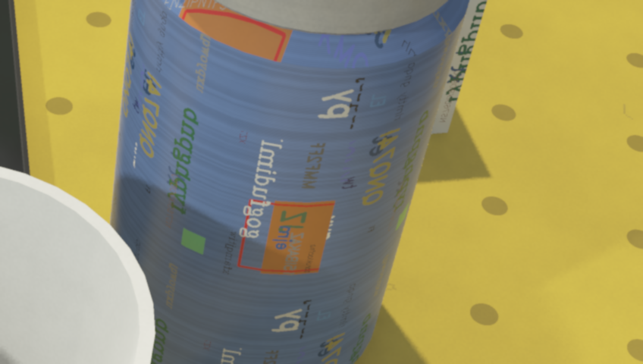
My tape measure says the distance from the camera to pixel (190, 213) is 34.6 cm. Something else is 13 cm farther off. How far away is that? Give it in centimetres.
It works out to 47.6 cm.
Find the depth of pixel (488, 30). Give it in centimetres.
That's 53.5 cm.
